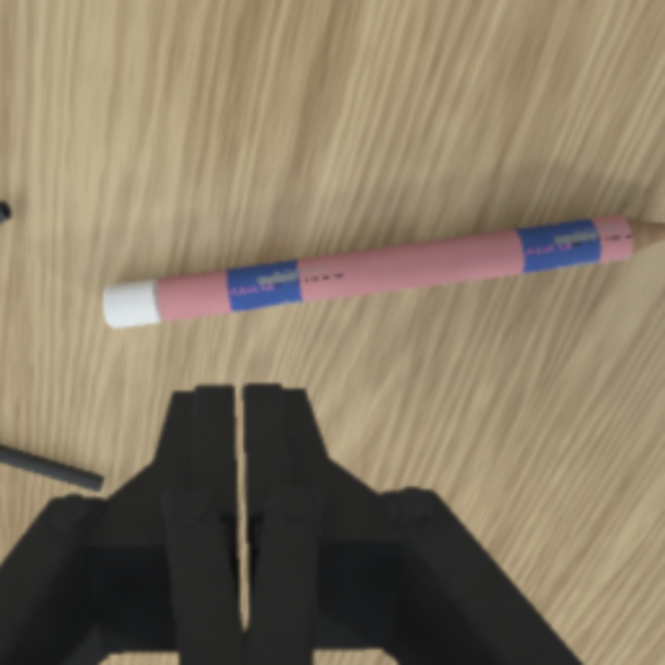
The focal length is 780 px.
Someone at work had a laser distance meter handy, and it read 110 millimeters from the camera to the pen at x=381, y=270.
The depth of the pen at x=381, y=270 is 110 millimeters.
